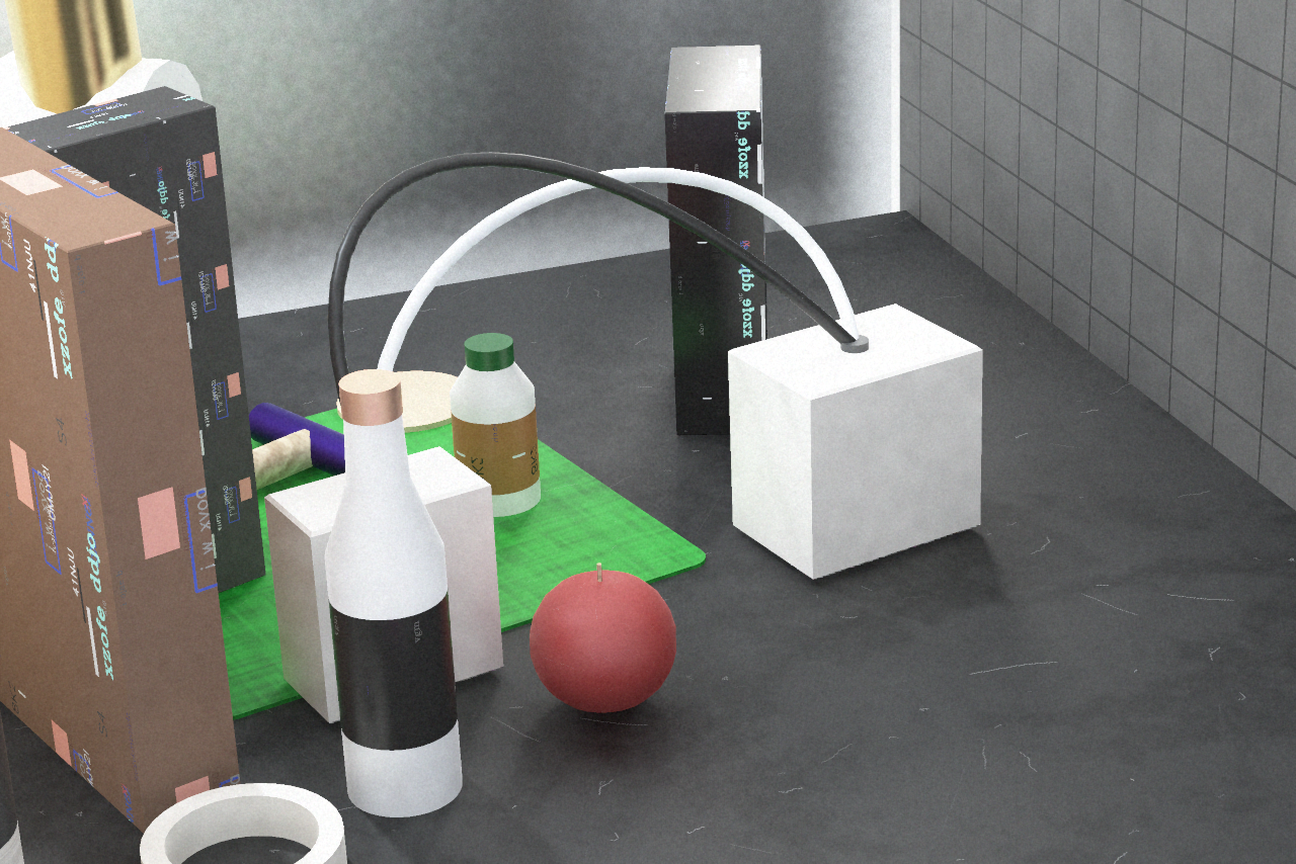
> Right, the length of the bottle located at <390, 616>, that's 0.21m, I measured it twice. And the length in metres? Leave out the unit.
0.21
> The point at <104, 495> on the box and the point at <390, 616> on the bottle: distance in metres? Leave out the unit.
0.13
